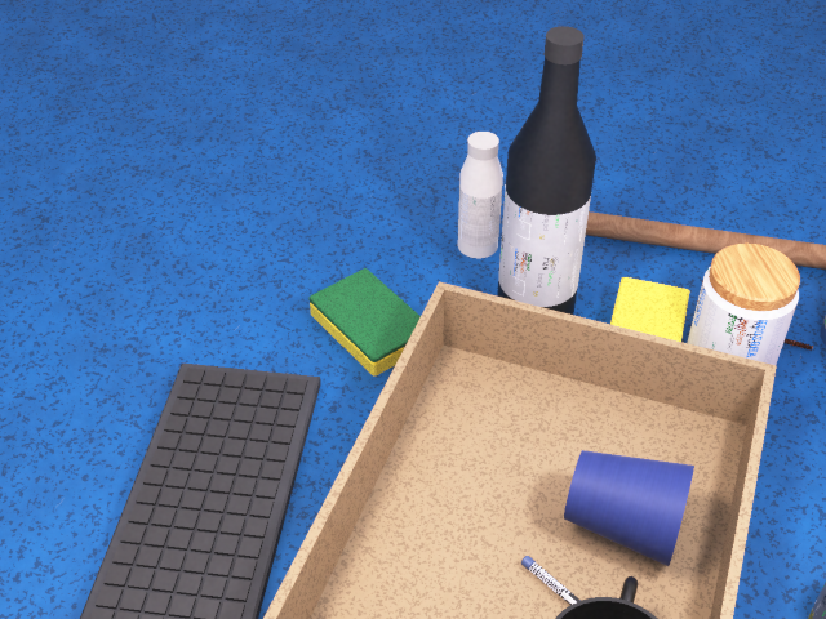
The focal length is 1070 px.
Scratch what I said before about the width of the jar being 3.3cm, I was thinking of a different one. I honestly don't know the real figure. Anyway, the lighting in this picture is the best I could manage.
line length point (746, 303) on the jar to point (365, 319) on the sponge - 34.3cm
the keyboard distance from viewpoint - 87cm
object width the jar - 7.9cm
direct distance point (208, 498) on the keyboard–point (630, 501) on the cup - 33.7cm
